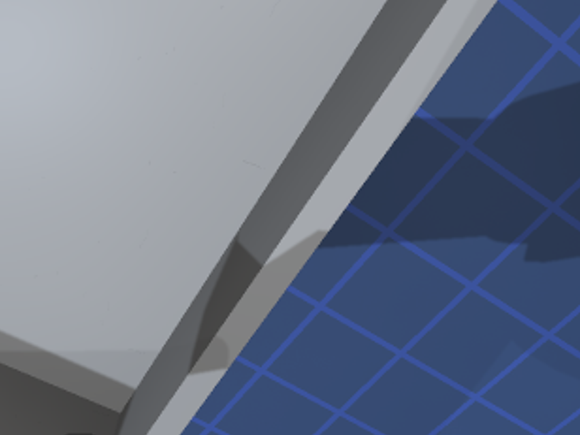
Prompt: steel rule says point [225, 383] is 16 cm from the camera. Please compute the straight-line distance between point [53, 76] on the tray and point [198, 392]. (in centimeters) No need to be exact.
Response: It comes to 7 cm.

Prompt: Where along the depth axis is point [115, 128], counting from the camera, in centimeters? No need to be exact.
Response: That's 12 cm.

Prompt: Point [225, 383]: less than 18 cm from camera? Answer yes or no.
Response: yes

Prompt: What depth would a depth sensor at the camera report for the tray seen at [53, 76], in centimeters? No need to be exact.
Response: It's 12 cm away.

